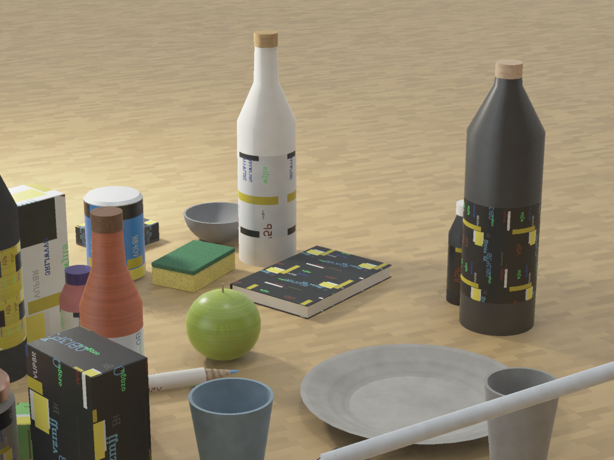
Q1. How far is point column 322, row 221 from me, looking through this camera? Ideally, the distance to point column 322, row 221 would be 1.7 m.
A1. 2.01 m.

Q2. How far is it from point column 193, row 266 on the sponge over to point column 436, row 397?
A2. 0.42 m.

